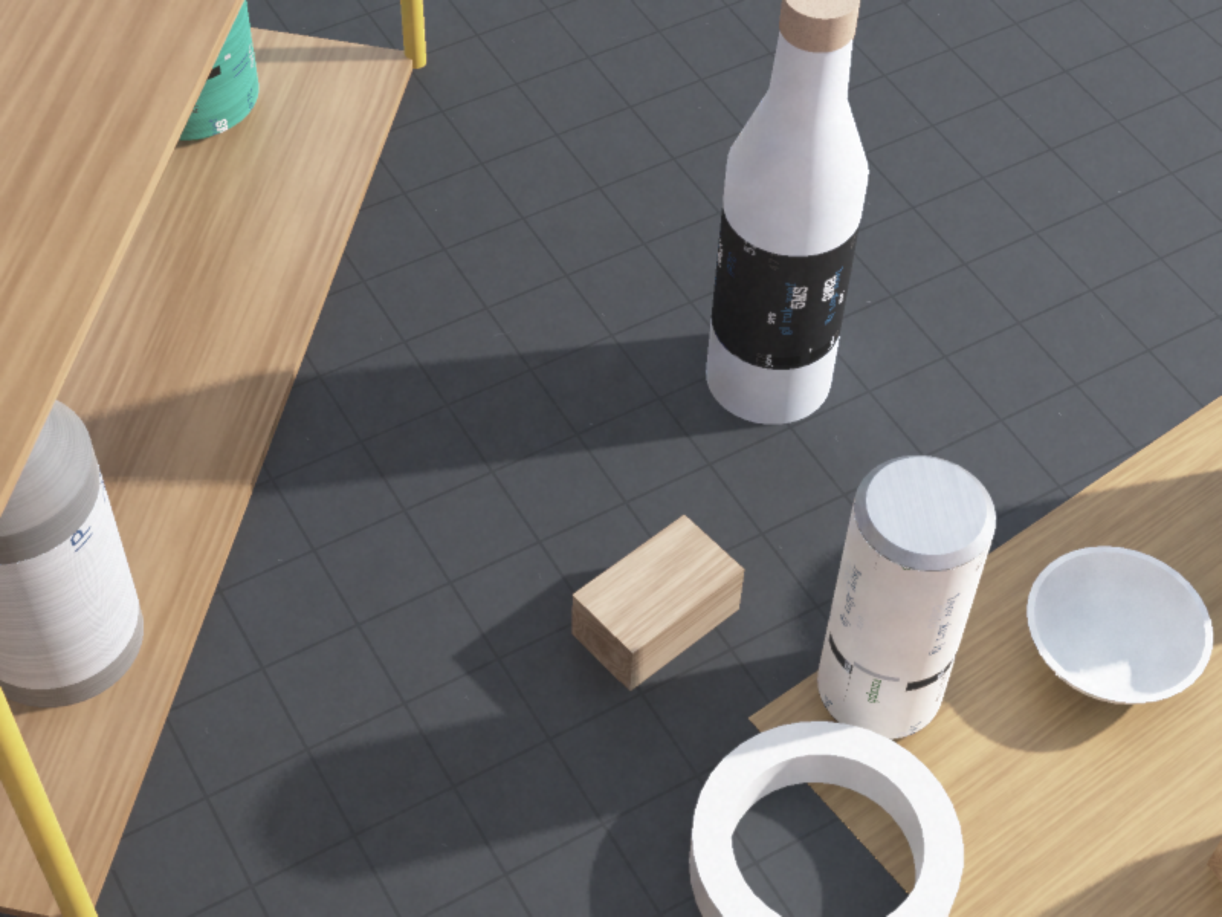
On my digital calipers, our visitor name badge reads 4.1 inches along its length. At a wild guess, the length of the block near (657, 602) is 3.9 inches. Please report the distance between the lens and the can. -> Approximately 29.2 inches
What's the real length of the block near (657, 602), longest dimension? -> Approximately 2.8 inches
